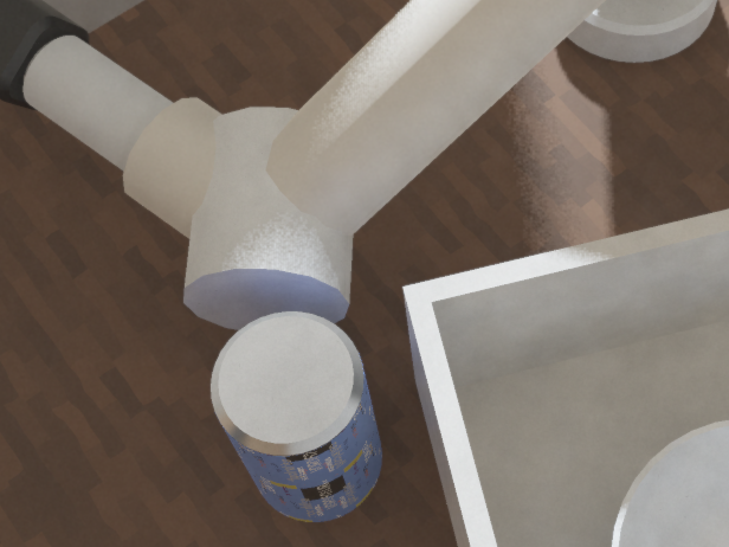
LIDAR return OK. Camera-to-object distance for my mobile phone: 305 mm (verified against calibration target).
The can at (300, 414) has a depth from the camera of 550 mm.
